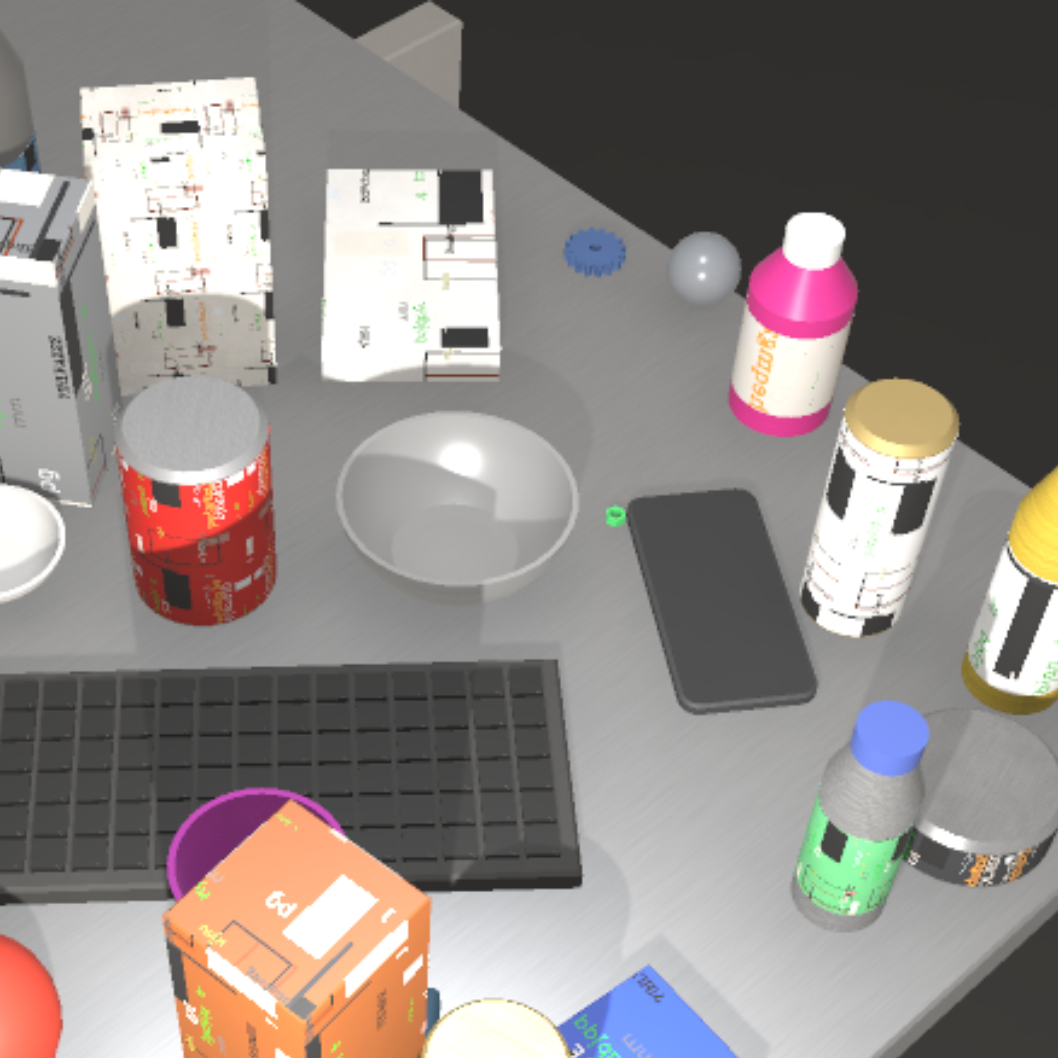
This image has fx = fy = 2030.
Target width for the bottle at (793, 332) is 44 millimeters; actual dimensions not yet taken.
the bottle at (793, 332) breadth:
54 millimeters
